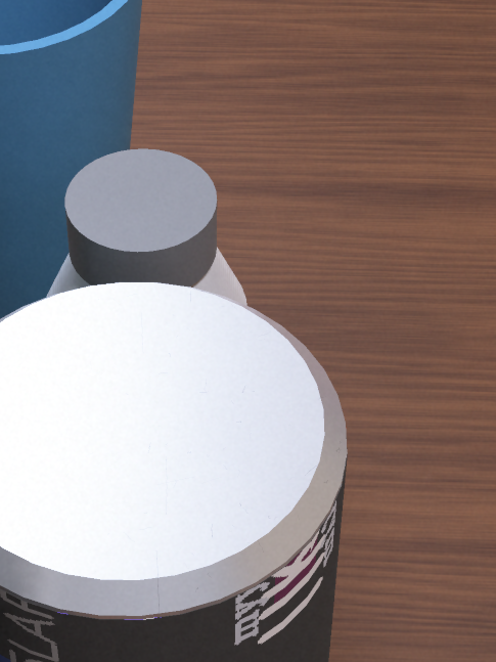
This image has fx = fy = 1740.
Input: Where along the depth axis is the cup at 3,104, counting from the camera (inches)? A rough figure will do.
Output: 15
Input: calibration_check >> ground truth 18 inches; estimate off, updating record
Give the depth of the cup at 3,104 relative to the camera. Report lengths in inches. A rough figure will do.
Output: 18
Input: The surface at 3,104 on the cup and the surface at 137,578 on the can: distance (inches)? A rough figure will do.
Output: 7
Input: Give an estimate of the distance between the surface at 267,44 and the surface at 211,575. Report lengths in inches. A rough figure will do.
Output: 14
